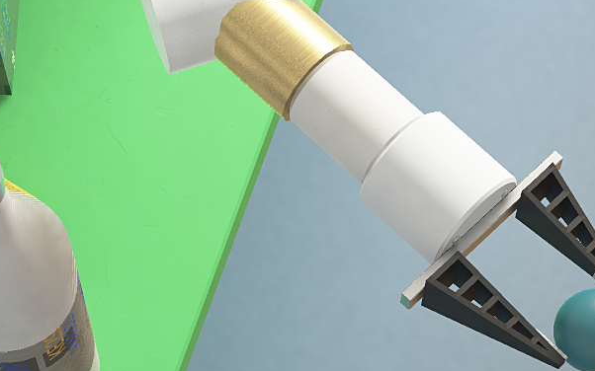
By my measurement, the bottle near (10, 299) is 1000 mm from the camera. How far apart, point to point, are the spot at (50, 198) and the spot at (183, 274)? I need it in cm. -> The straight-line distance between the spot at (50, 198) and the spot at (183, 274) is 7 cm.
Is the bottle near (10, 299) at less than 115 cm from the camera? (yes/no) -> yes
